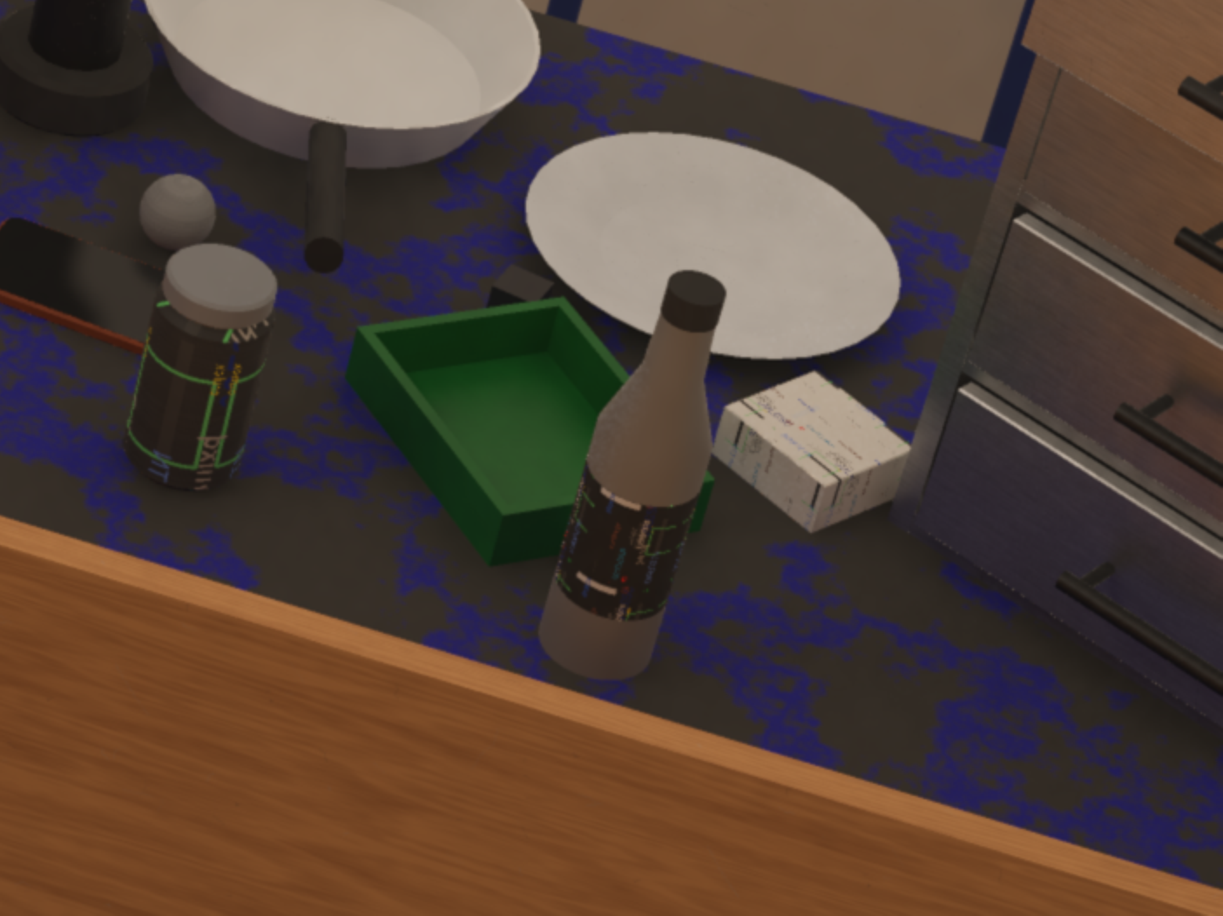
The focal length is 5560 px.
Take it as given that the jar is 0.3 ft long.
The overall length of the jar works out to 0.3 ft.
